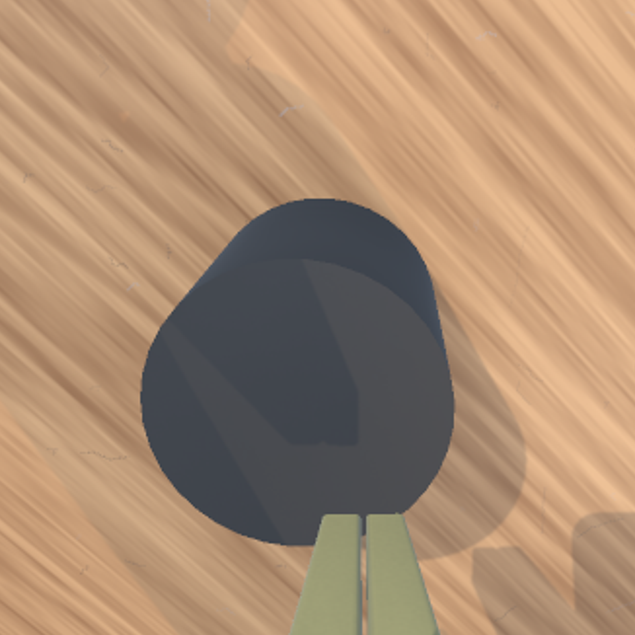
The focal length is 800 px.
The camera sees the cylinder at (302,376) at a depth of 5.6 inches.
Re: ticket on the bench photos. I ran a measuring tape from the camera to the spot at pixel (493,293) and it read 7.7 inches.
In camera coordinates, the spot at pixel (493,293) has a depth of 7.7 inches.
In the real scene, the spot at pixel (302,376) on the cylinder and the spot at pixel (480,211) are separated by 2.9 inches, point to point.
